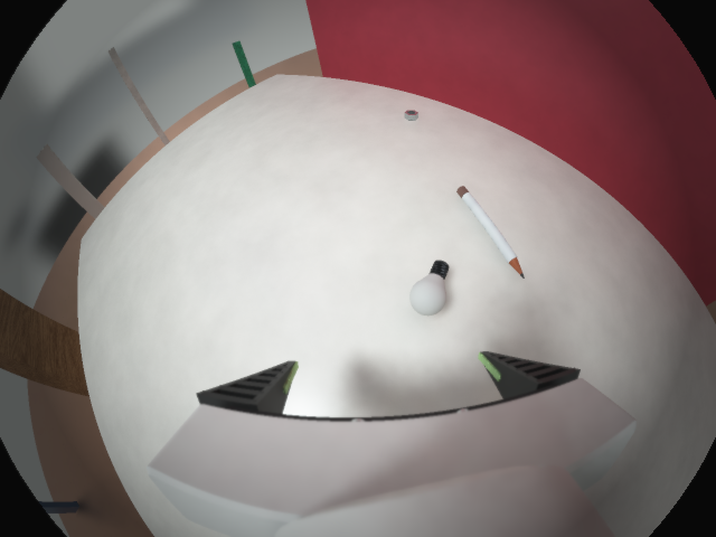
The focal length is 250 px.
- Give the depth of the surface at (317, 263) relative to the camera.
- 8.9 inches
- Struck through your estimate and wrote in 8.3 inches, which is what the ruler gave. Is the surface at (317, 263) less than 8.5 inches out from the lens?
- yes
